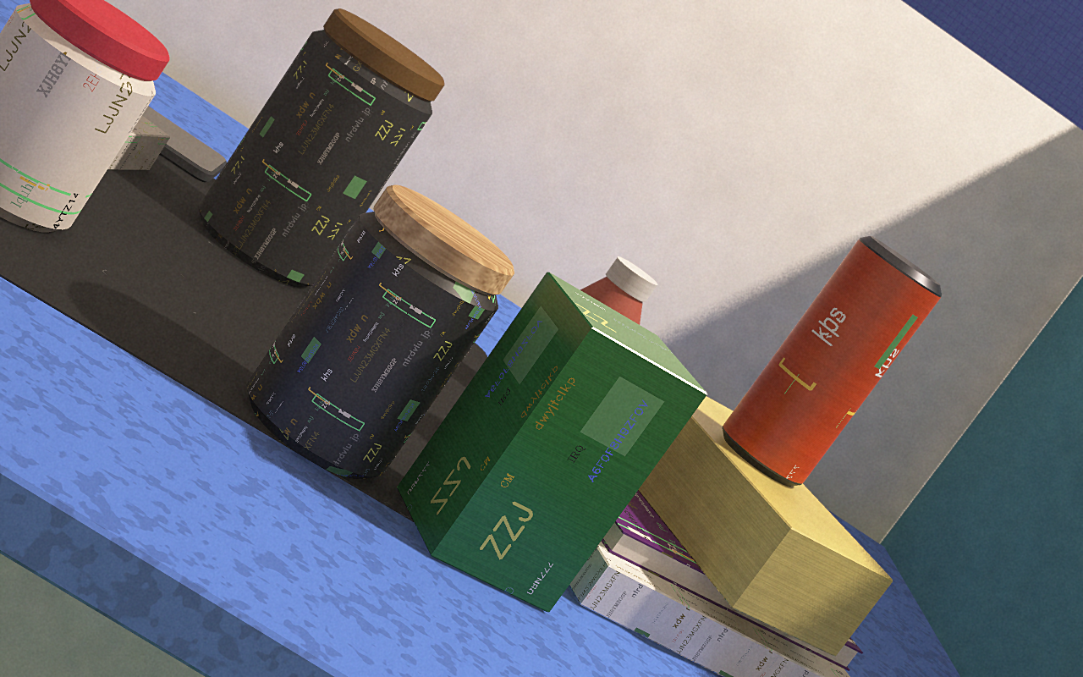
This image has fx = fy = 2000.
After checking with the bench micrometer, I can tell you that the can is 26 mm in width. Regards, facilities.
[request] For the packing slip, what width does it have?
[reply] Using the given value, 26 mm.
